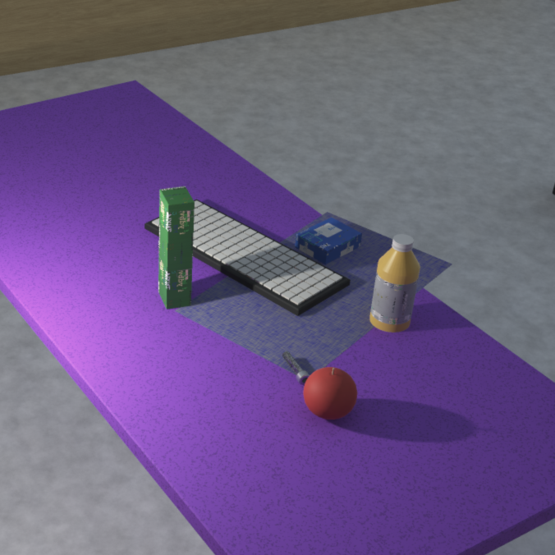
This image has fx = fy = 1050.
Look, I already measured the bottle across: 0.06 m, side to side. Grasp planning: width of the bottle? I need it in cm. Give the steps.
True size = 6.0 cm (as stated)
There's nothing to calculate: the width is 6.0 cm.
